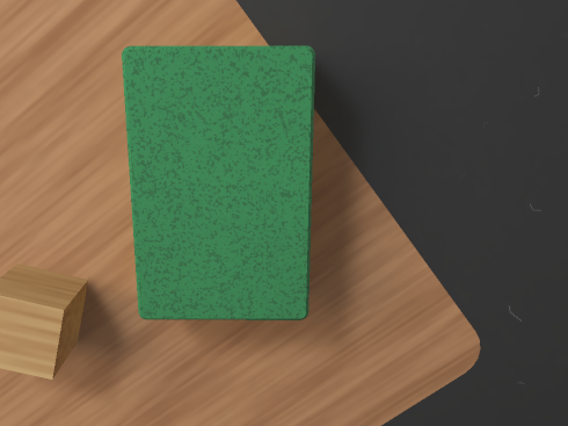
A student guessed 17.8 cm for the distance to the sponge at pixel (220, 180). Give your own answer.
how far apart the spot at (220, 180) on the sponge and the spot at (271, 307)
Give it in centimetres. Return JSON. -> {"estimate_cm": 4.5}
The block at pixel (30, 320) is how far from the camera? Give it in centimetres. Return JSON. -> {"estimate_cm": 18.2}
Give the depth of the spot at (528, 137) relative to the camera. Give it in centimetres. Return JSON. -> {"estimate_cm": 20.1}
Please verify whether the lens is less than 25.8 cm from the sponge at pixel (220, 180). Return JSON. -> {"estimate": true}
